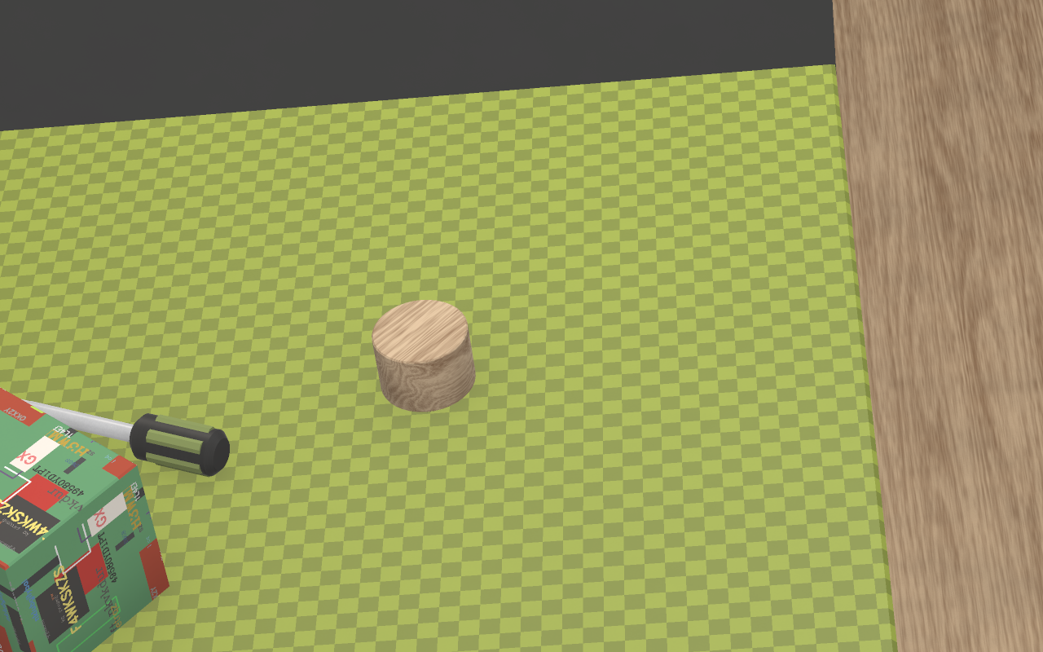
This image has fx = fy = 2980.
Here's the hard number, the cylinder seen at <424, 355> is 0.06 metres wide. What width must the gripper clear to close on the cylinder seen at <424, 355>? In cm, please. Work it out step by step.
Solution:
True size = 6.0 cm, as given
Answer: 6.0 cm
